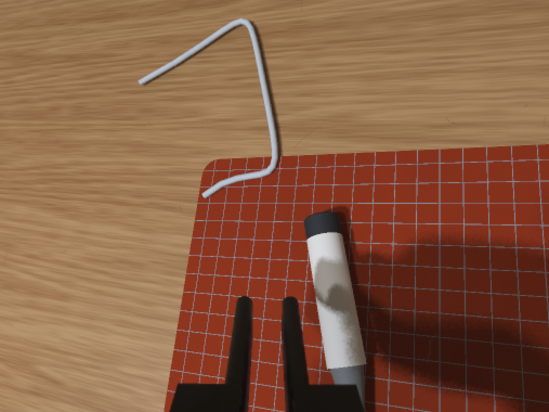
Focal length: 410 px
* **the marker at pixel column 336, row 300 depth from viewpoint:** 18.5 centimeters
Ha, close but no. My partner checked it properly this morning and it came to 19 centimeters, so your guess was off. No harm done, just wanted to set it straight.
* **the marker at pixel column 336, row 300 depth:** 19 centimeters
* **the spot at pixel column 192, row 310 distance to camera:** 23.1 centimeters
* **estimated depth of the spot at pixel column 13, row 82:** 35.5 centimeters
